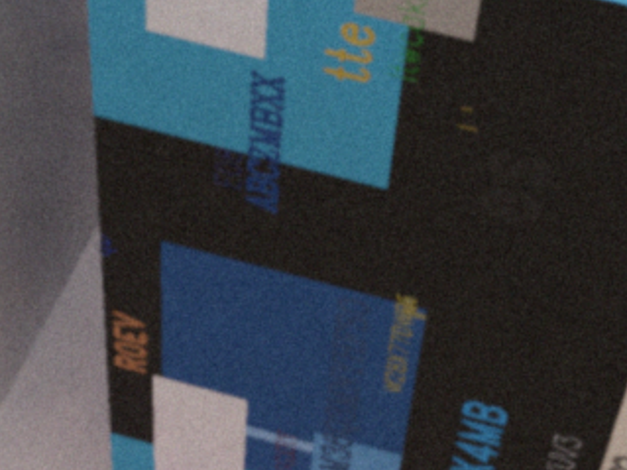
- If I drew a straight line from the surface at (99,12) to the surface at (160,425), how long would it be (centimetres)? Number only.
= 10.8
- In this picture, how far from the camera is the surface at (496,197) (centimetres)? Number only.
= 30.1
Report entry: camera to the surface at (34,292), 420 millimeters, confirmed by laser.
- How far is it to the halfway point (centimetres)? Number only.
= 21
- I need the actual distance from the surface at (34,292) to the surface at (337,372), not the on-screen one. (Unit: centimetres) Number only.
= 8.8
